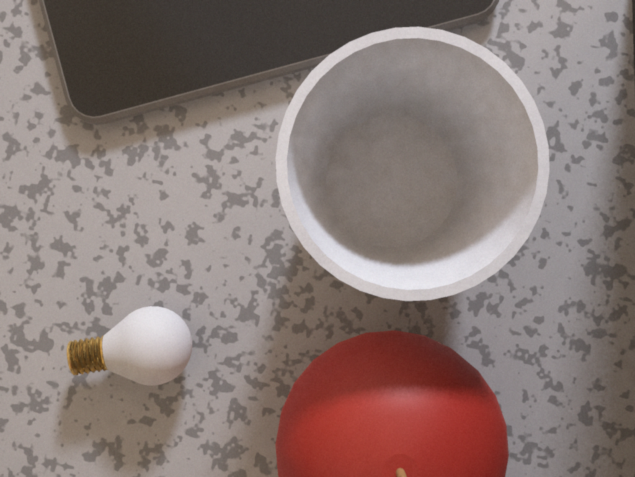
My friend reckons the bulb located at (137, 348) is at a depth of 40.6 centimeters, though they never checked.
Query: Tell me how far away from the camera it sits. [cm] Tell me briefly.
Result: Roughly 30.2 centimeters.
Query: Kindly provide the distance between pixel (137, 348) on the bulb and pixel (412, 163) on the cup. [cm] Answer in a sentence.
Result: They're about 11.1 centimeters apart.
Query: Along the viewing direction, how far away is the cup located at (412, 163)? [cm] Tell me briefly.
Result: Roughly 32.4 centimeters.
